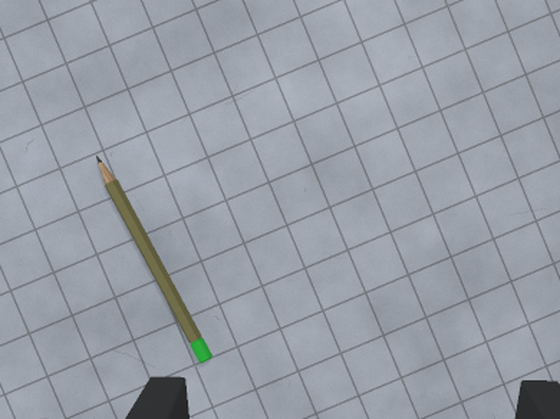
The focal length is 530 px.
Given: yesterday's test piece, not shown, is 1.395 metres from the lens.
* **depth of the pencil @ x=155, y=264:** 0.307 metres
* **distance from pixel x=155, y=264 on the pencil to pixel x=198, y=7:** 0.154 metres
